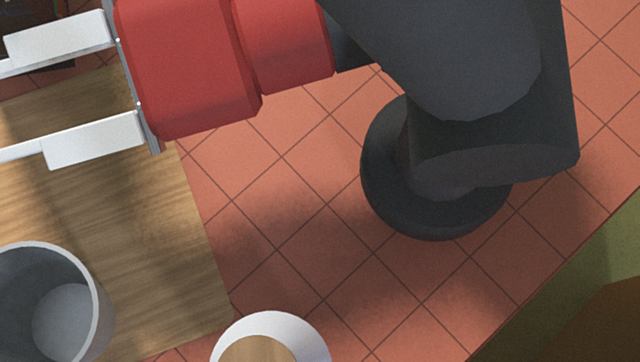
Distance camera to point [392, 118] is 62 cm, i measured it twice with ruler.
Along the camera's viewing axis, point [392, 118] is 62 cm out.
